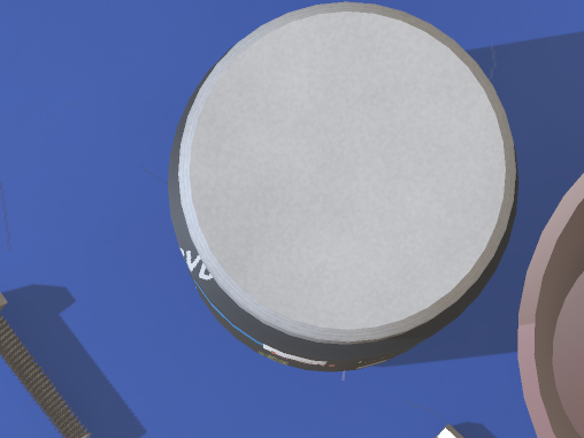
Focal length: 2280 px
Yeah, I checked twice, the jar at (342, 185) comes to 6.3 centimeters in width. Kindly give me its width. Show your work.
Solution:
True size ≈ 6.3 cm (given)
So the width is 6.3 cm.
